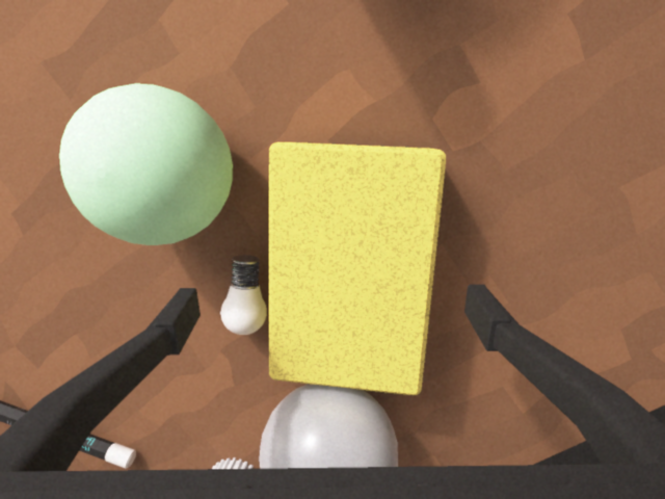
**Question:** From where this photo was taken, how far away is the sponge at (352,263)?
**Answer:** Along the camera's viewing axis, the sponge at (352,263) is 174 mm out.

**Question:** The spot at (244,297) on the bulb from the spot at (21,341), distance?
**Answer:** Taking depth into account, the spot at (244,297) on the bulb and the spot at (21,341) are 156 mm apart.

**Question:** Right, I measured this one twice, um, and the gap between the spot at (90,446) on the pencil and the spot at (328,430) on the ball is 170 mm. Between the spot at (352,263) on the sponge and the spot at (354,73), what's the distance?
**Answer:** Straight-line distance, the spot at (352,263) on the sponge to the spot at (354,73): 88 mm.

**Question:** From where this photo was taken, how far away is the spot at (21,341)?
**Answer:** The distance between the lens and the spot at (21,341) is 253 mm.

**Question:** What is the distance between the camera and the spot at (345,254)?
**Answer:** Seen from the camera, the spot at (345,254) lies at a depth of 174 mm.

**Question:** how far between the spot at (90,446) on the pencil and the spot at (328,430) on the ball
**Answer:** A straight line from the spot at (90,446) on the pencil to the spot at (328,430) on the ball would be 170 mm long.

